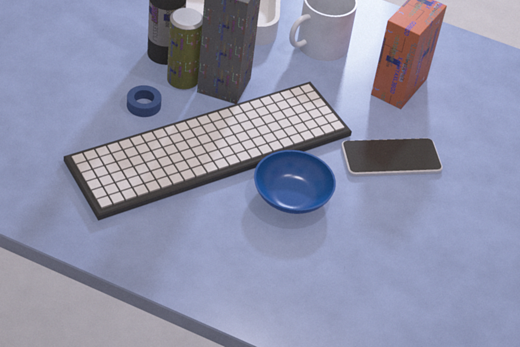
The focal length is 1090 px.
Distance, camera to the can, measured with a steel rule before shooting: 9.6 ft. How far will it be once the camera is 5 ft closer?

4.6 ft.

